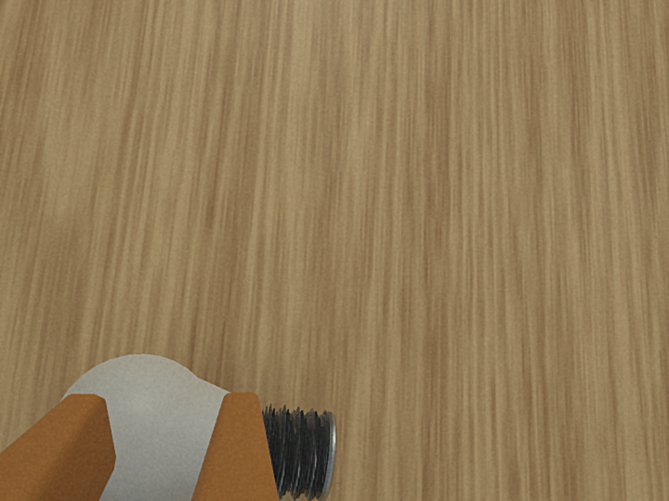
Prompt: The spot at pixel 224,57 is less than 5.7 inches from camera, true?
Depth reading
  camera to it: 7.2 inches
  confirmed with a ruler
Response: no

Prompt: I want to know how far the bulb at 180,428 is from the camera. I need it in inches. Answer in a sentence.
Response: The depth is 5 inches.

